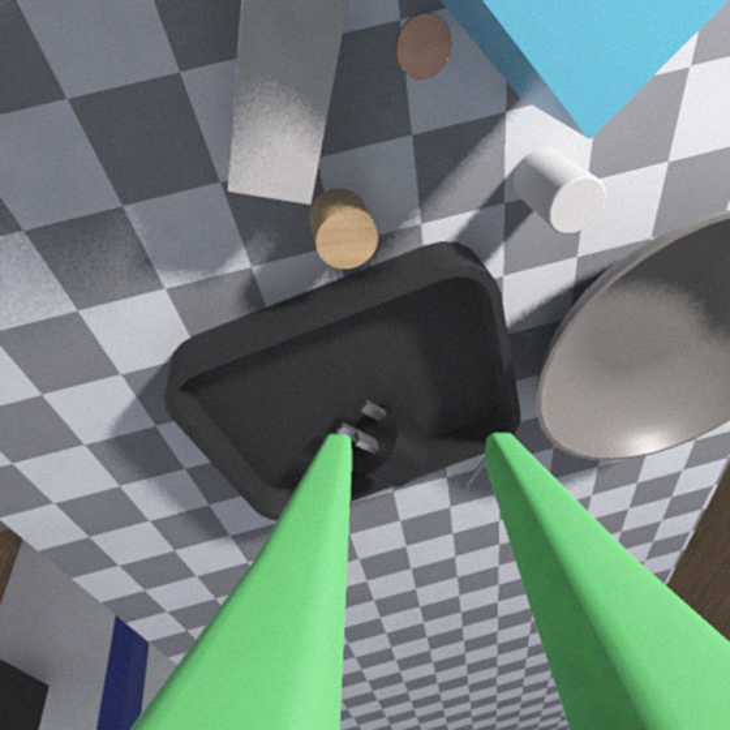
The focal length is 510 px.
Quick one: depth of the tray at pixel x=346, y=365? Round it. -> approx. 30 centimeters
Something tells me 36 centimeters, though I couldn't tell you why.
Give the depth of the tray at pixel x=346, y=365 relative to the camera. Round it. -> approx. 30 centimeters
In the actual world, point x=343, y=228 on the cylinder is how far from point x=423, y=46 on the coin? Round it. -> approx. 8 centimeters
